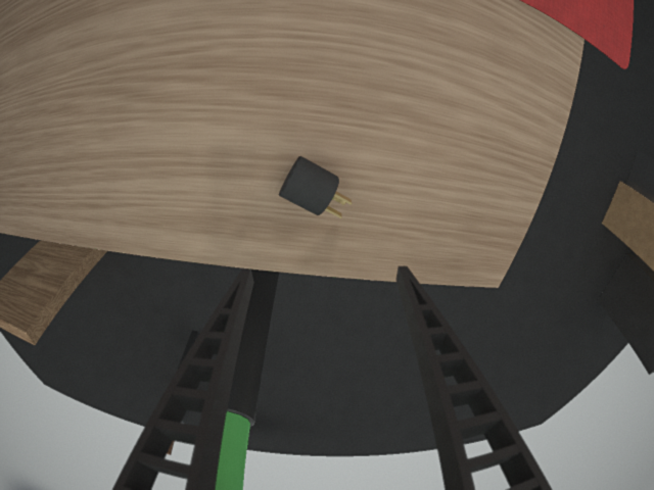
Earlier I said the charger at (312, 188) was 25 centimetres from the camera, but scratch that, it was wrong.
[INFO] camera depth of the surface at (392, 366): 191.8 centimetres.
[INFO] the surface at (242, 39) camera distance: 15.4 centimetres.
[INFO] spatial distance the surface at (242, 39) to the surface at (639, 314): 268.9 centimetres.
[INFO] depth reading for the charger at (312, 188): 18.4 centimetres.
